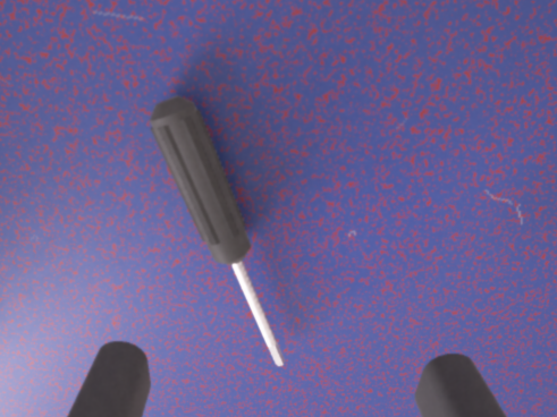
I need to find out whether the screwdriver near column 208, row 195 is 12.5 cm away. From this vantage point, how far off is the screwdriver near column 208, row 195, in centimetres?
approx. 10.2 cm

